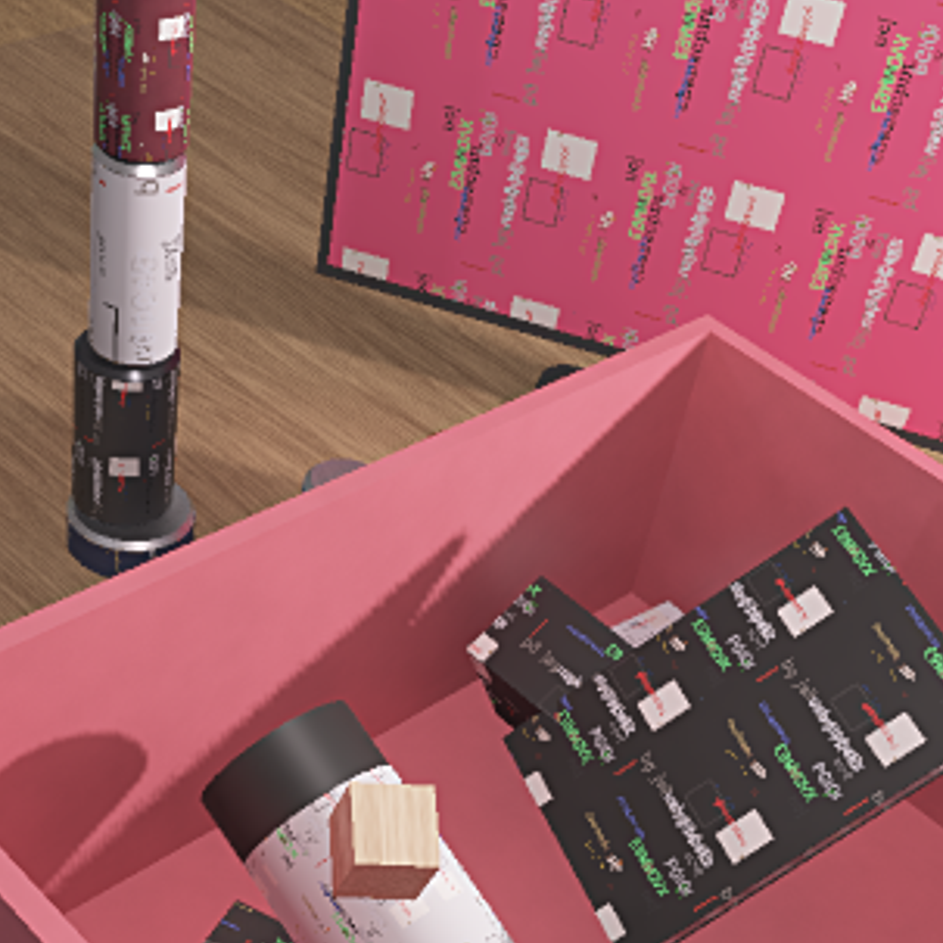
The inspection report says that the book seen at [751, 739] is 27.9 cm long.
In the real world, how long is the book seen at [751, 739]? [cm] 27.9 centimetres.
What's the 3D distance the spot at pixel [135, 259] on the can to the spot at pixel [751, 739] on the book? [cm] Around 53.4 centimetres.
